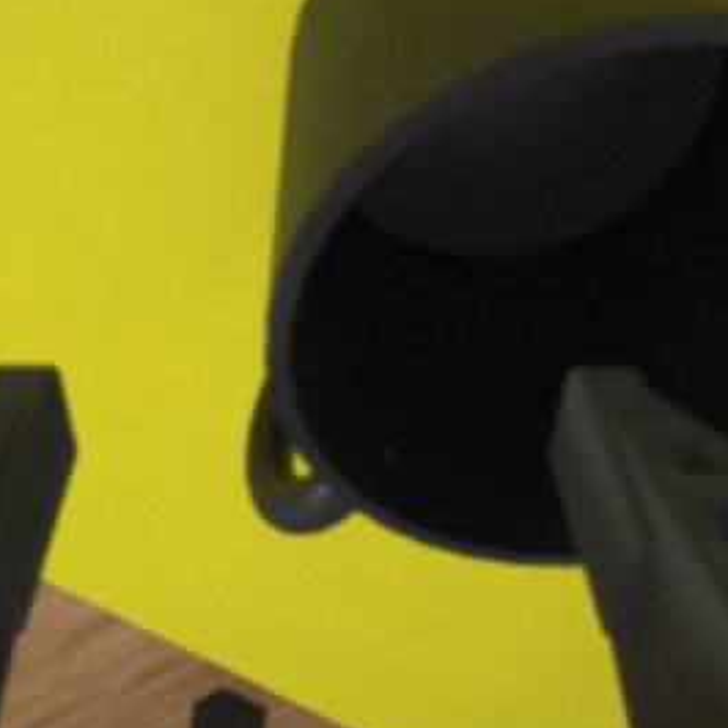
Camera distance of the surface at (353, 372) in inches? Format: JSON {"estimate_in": 5.4}
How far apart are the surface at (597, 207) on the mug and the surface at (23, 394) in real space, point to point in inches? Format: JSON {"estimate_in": 5.2}
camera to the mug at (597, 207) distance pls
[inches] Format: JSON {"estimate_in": 7.1}
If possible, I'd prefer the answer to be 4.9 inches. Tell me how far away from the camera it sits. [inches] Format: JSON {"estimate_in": 7.1}
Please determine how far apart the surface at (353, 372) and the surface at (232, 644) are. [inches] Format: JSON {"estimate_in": 7.9}
